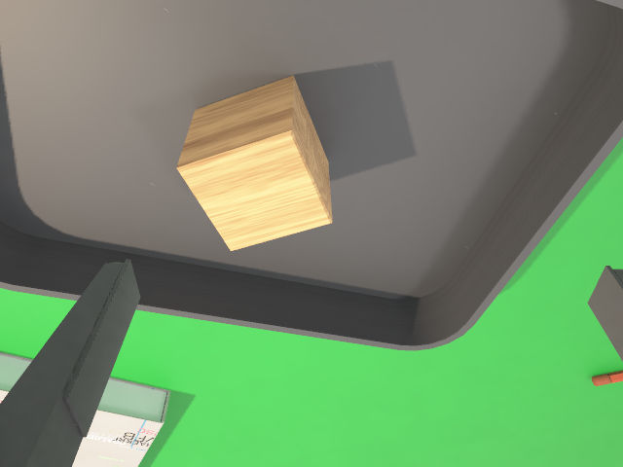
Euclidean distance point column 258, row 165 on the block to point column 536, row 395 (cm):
31.5
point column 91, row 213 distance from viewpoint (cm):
25.1
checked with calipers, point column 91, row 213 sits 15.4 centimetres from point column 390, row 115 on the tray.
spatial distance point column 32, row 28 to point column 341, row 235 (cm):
16.2
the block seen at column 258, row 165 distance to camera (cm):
17.9
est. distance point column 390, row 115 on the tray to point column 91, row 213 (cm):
15.4
